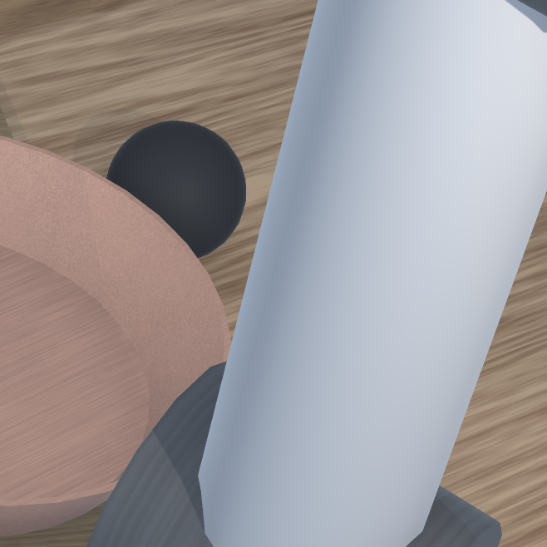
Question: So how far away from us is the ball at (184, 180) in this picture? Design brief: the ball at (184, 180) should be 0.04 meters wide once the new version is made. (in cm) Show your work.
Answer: Actual span ≈ 6.4 cm
Edge pixels: (136, 133), (238, 223)
Apparent span = √((238 - 136)² + (223 - 133)²) = 136 px
Focal length ≈ 2640 px
Depth = focal length · actual span / apparent span = 2640 · 6.4 / 136 = 124.2 cm
